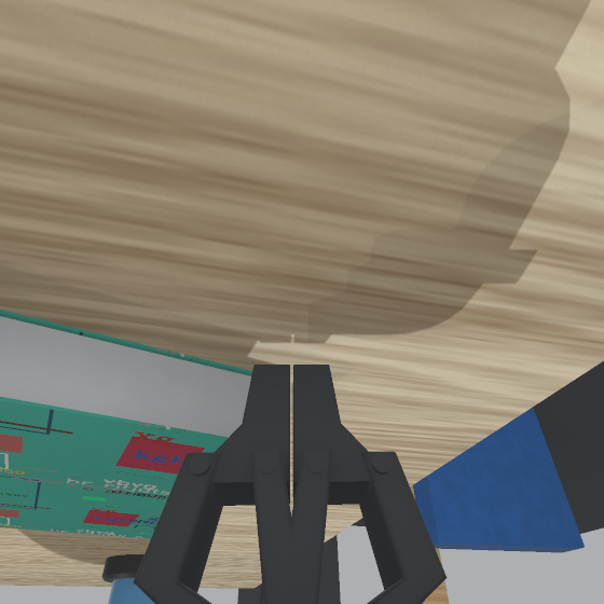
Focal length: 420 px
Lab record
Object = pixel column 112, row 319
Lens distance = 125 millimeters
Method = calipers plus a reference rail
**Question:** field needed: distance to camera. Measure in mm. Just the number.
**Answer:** 125

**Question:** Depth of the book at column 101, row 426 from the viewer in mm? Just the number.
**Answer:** 122

